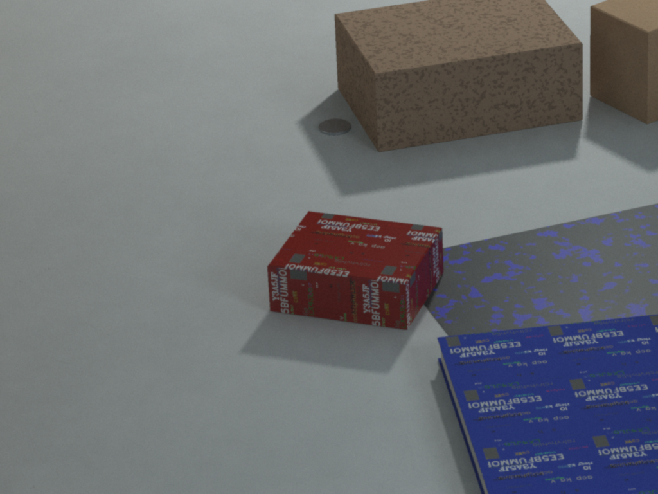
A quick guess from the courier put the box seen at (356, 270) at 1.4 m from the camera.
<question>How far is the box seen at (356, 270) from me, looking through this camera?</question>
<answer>1.48 m.</answer>
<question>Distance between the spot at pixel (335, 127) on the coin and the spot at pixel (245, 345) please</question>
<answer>0.27 m.</answer>
